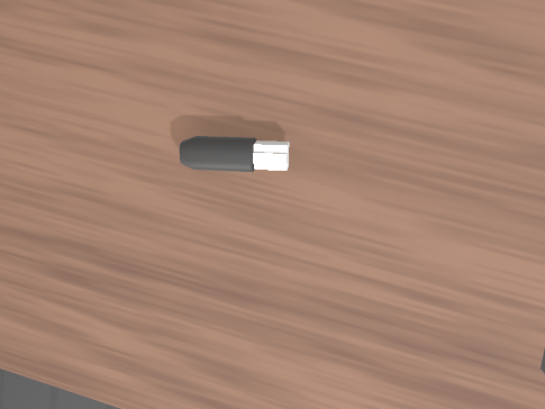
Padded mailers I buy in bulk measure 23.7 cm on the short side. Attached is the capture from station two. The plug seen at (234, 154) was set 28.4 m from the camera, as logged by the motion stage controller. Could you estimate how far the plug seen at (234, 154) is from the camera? 28.4 m can't be right. It looks like about 28.4 cm.
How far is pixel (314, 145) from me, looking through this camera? around 29.1 cm
